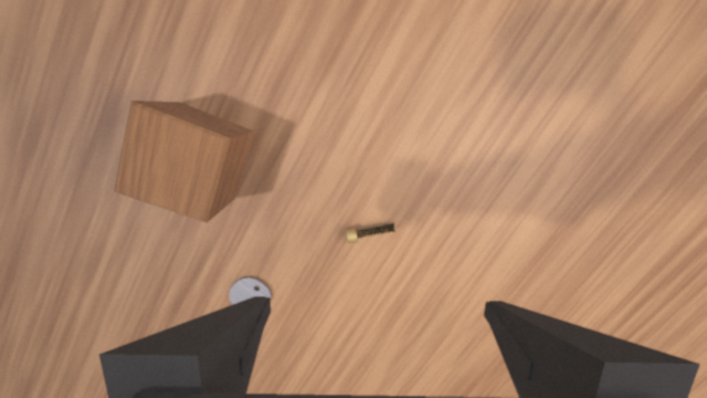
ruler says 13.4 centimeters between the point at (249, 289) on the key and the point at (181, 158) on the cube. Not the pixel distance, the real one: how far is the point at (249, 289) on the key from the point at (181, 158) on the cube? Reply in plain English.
No need to estimate: it's 13.4 centimeters.

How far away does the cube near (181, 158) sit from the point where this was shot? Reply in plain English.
That's 18 centimeters.

